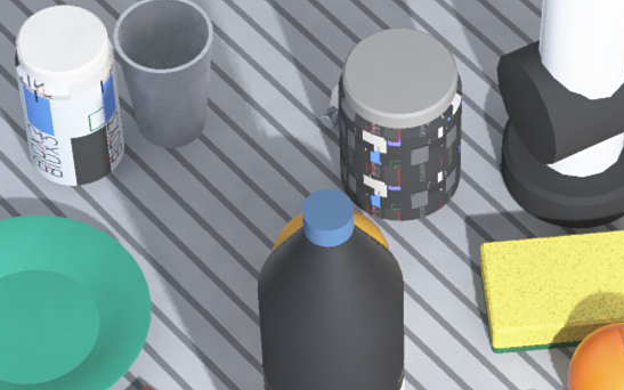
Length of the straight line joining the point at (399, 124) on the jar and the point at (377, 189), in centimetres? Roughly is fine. 8 centimeters
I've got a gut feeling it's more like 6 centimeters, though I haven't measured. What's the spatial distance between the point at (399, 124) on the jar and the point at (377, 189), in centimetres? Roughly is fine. 8 centimeters
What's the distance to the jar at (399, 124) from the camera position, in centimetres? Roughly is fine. 212 centimeters
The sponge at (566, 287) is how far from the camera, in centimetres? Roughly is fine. 214 centimeters
